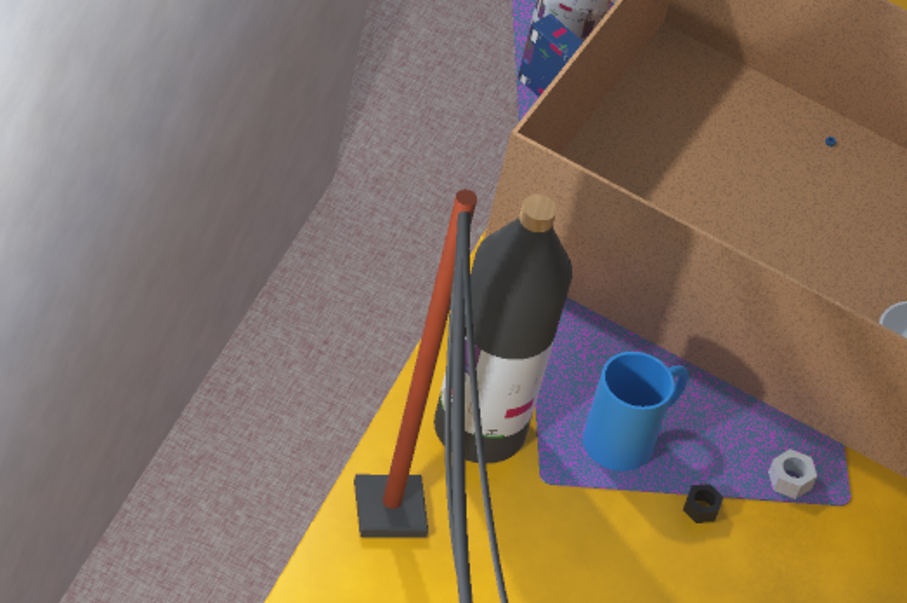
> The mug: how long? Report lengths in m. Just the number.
0.11
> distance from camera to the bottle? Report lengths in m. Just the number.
2.9
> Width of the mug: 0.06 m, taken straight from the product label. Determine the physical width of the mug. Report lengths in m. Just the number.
0.06
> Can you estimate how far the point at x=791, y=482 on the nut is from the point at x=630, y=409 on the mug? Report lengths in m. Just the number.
0.17
